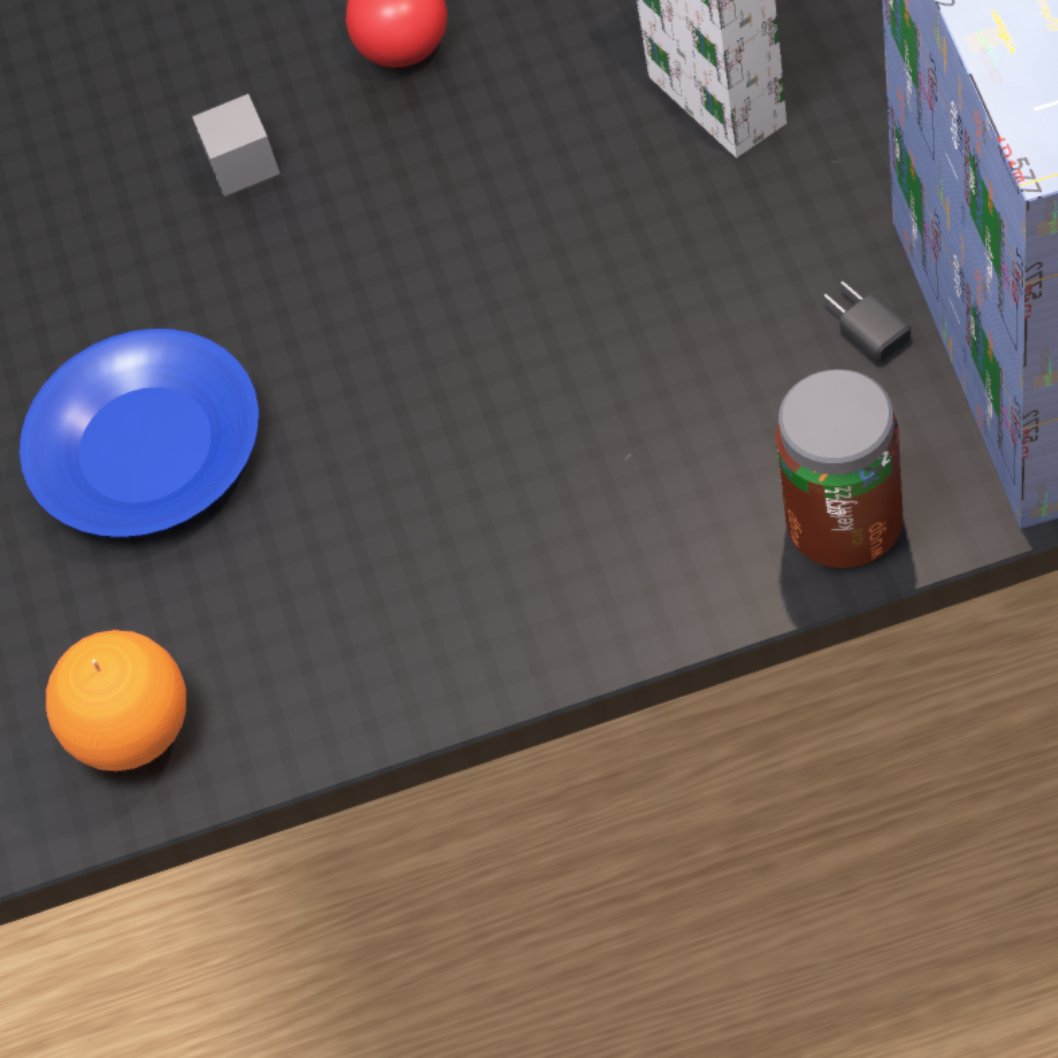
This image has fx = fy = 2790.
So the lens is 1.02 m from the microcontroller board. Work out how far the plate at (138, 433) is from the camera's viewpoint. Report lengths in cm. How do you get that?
Real size ~ 14.4 cm
Endpoints: (26, 479), (252, 385)
Size in pixels = sqrt((252 - 26)**2 + (479 - 385)**2) = 245 px
Distance = focal length * real size / size in pixels = 2790 * 14.4 / 245 = 164.0 cm
